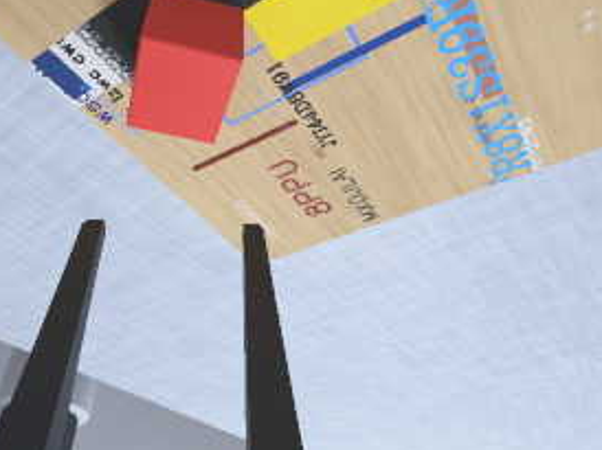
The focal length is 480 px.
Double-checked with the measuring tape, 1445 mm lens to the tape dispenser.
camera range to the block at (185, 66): 146 mm
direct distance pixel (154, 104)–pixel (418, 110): 118 mm
